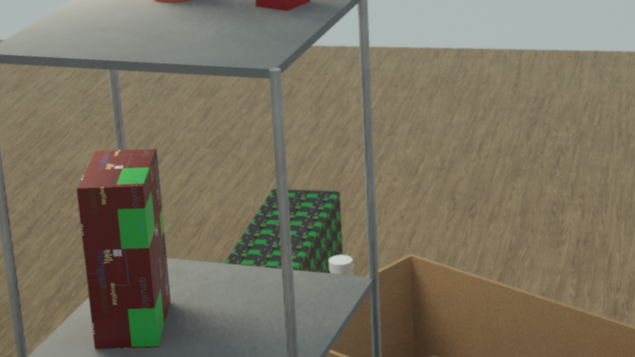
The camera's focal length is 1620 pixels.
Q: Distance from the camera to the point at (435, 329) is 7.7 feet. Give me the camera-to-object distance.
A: 7.7 feet
